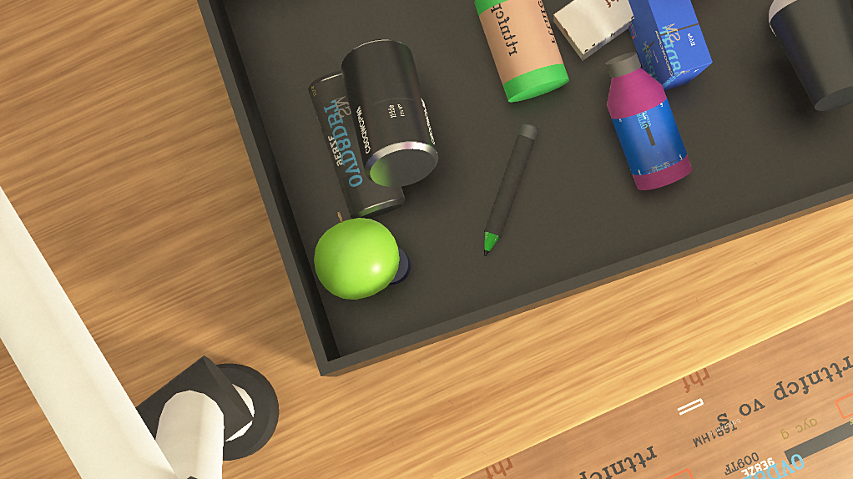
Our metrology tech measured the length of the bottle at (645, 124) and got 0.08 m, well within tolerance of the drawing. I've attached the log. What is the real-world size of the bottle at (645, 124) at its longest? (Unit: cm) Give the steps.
Actual span ~ 8.0 cm (your figure)
So the length is 8.0 cm.
